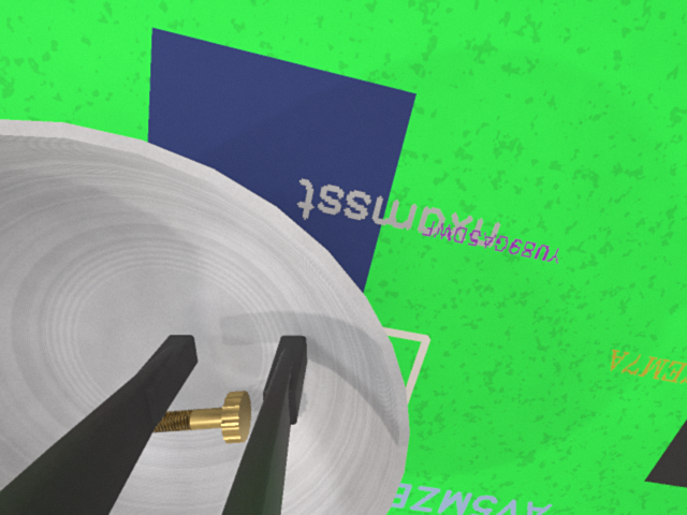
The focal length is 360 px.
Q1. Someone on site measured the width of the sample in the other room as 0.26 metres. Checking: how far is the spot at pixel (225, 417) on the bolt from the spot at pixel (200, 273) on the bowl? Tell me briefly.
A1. Estimated: 0.06 metres.

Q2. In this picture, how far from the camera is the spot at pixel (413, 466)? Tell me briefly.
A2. The spot at pixel (413, 466) sits about 0.18 metres away.

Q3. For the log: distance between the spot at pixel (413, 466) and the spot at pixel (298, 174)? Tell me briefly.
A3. Around 0.15 metres, point to point.

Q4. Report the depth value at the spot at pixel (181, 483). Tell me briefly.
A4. 0.16 metres, roughly.

